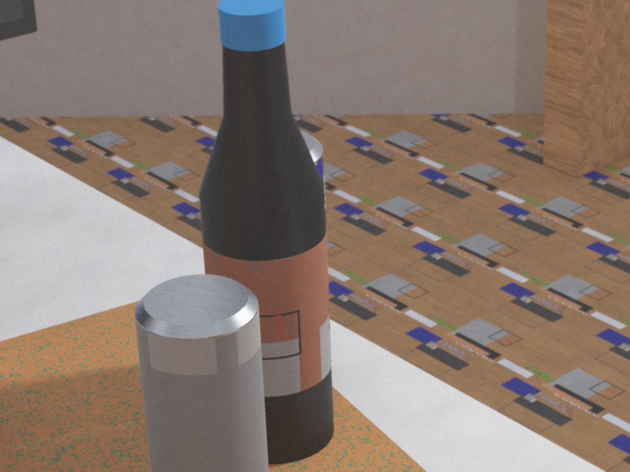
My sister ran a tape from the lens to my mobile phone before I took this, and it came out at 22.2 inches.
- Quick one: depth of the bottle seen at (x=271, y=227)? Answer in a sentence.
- The camera sees the bottle seen at (x=271, y=227) at a depth of 31.6 inches.
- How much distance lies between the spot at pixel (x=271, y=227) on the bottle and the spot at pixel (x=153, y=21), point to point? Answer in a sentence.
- Measured point to point, the spot at pixel (x=271, y=227) on the bottle and the spot at pixel (x=153, y=21) are 110.6 inches apart.
